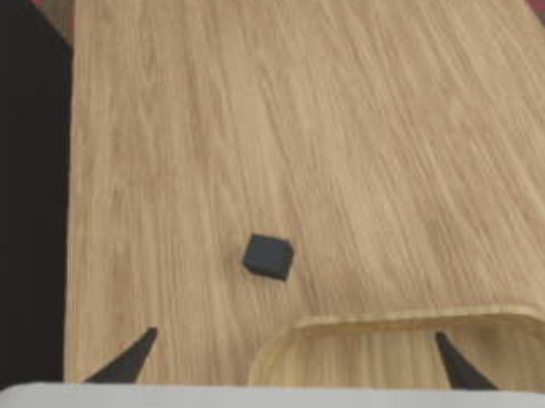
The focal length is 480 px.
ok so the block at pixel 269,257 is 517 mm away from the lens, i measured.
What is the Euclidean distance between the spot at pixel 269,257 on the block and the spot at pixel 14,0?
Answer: approx. 1164 mm
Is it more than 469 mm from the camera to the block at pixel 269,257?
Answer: yes
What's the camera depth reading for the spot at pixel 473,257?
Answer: approx. 504 mm
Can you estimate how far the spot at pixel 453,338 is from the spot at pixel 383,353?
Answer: approx. 70 mm
